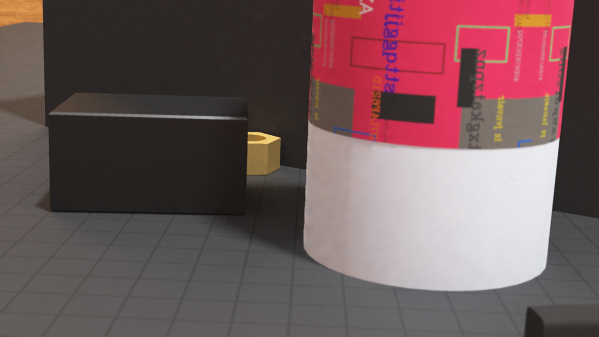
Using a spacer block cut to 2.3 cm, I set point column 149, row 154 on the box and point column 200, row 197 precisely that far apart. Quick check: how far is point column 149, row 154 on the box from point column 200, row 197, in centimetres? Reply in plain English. From what you told me, 2.3 centimeters.
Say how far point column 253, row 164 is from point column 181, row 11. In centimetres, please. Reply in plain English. Straight line: 8.6 centimeters.
